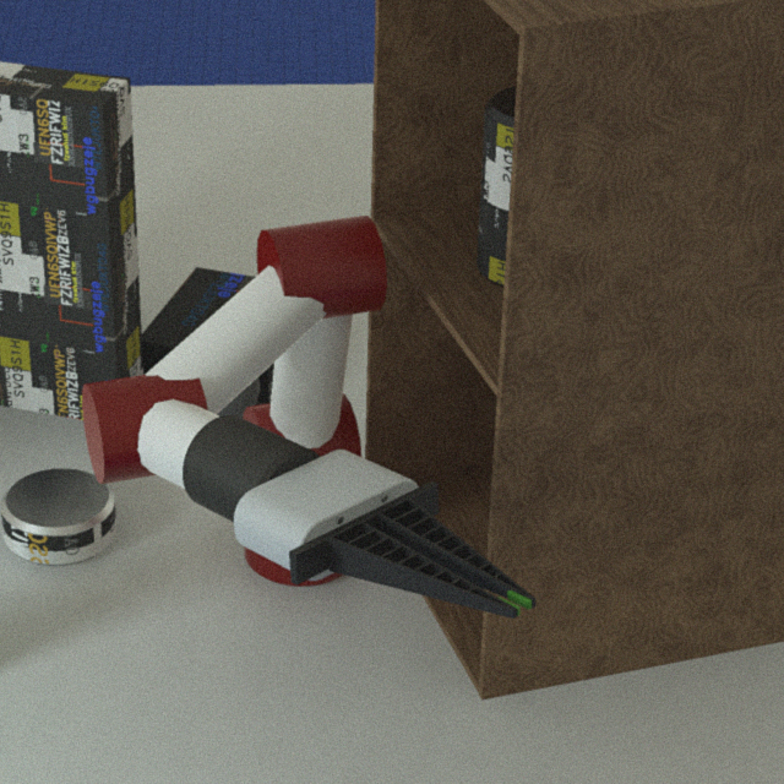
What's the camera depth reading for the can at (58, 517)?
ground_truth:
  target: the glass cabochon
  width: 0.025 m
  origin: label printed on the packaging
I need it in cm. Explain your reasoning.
Physical span ≈ 8.4 cm
Opposite edges: (1, 516), (115, 516)
Span in pixels = 115 − 1 = 114 px
Focal length ≈ 2050 px
Distance from the camera = focal length × physical span ÷ span in pixels = 2050 × 8.4 ÷ 114 = 151.1 cm
